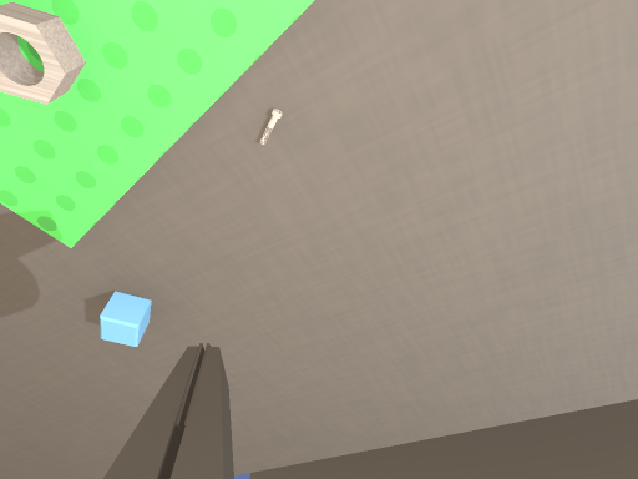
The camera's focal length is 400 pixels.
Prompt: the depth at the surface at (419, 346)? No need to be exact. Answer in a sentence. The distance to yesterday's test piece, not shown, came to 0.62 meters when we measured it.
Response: The z-distance from the camera to the surface at (419, 346) is 0.29 meters.

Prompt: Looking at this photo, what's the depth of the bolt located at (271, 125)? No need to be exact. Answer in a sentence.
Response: Measured from the camera, the bolt located at (271, 125) is 0.19 meters away.

